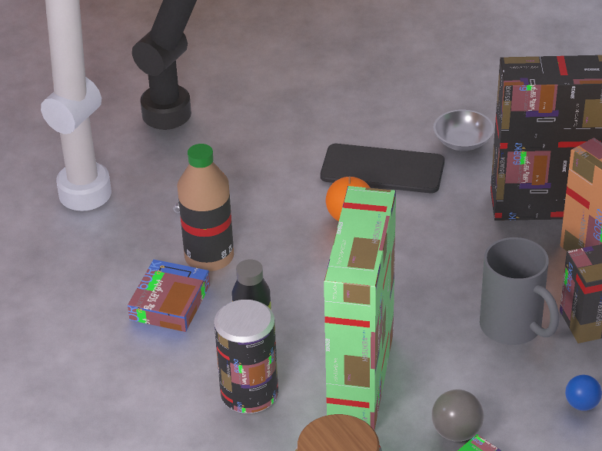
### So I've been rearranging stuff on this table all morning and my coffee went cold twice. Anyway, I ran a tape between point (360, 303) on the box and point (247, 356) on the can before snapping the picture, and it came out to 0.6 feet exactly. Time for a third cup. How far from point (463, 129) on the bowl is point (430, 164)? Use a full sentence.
The direct distance between point (463, 129) on the bowl and point (430, 164) works out to 0.4 feet.

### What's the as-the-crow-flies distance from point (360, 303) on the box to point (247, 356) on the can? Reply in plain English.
Straight-line distance, point (360, 303) on the box to point (247, 356) on the can: 0.6 feet.

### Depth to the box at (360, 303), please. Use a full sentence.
The distance from the camera to the box at (360, 303) is 6 feet.

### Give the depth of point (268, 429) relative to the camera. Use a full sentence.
The camera is separated from point (268, 429) by 6.5 feet.

